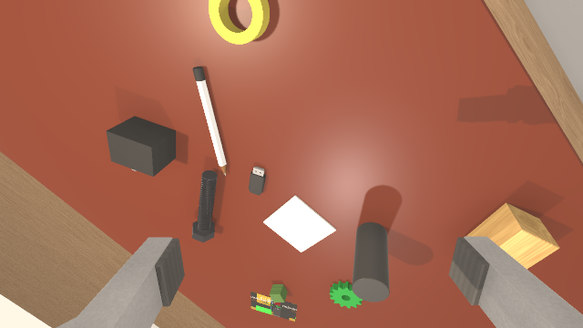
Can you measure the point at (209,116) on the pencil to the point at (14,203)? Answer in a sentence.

Going straight from the point at (209,116) on the pencil to the point at (14,203) covers 105 inches.

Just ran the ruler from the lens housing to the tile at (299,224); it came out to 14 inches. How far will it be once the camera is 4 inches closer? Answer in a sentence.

That would be 10 inches.

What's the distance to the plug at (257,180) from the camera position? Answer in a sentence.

The plug at (257,180) has a depth from the camera of 13 inches.

